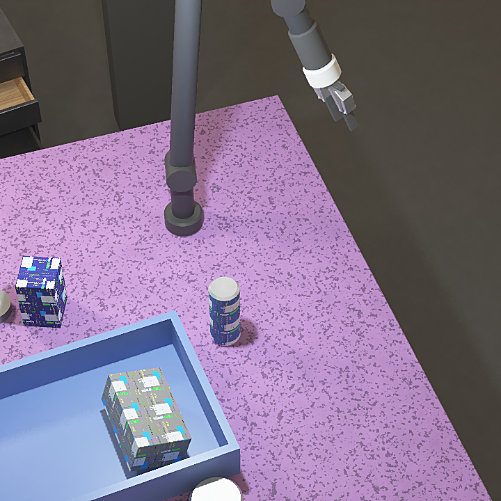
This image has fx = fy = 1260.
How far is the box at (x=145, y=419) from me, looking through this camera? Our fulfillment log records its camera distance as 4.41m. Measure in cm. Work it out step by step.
Distance = 441.0 cm (from the question)
No estimate is needed, so the answer is 441.0 cm.
